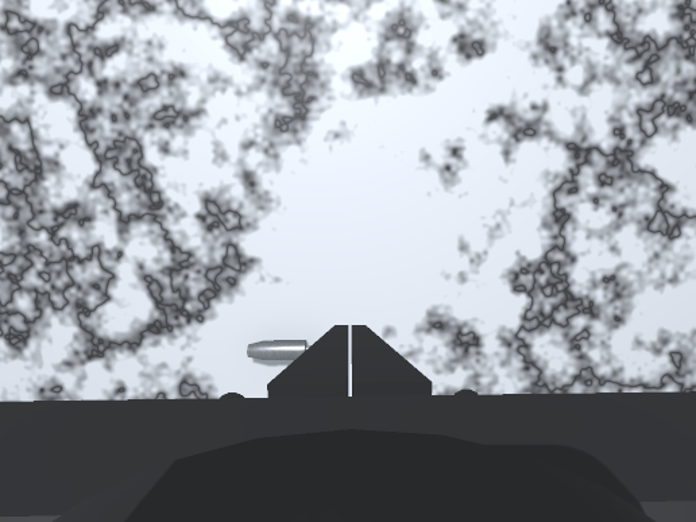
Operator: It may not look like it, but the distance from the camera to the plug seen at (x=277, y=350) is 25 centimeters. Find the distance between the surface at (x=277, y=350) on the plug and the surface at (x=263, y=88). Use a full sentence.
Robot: In the real scene, the surface at (x=277, y=350) on the plug and the surface at (x=263, y=88) are separated by 16 centimeters, point to point.
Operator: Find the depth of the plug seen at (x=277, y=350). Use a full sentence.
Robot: Seen from the camera, the plug seen at (x=277, y=350) lies at a depth of 25 centimeters.
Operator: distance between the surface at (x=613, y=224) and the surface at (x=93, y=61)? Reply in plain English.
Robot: Straight-line distance, the surface at (x=613, y=224) to the surface at (x=93, y=61): 33 centimeters.
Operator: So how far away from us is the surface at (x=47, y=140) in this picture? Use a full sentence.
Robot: Measured from the camera, the surface at (x=47, y=140) is 25 centimeters away.
